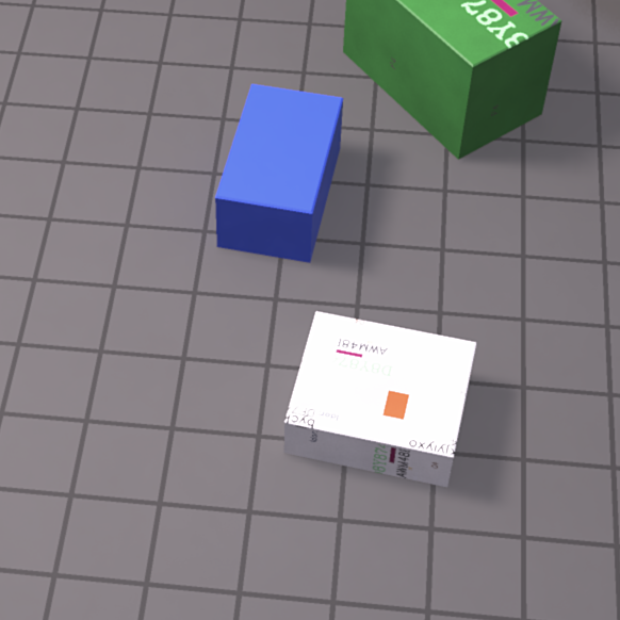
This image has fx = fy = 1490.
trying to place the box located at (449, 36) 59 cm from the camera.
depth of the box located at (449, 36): 83.7 cm.
